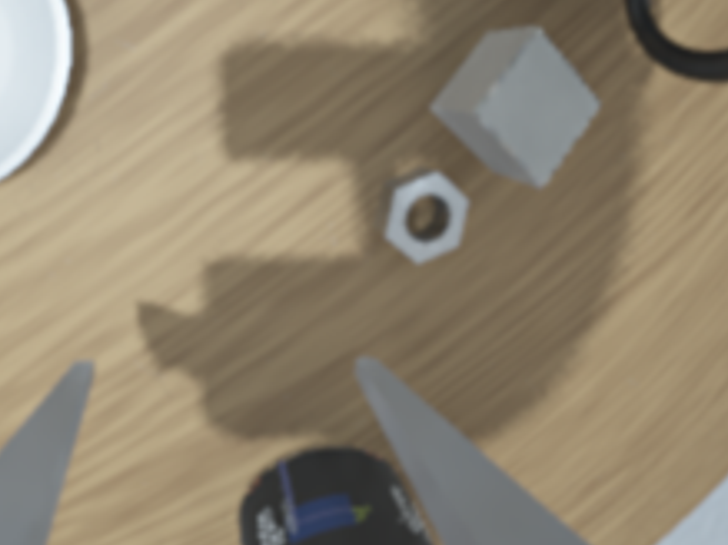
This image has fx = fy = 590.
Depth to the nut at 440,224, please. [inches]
7.7 in
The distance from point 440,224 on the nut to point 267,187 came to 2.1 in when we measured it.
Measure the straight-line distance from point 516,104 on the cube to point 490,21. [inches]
1.6 in
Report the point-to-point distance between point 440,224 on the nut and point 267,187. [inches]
2.1 in
